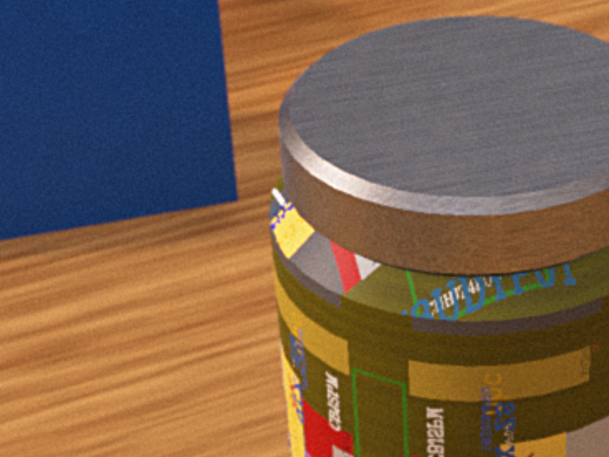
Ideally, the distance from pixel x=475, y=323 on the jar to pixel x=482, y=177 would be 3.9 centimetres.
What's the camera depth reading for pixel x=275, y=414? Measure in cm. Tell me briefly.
Looks like 38.5 centimetres.

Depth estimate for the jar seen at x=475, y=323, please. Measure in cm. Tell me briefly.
27.7 centimetres, roughly.

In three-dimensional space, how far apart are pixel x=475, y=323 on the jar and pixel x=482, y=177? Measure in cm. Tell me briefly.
Approximately 2.3 centimetres.

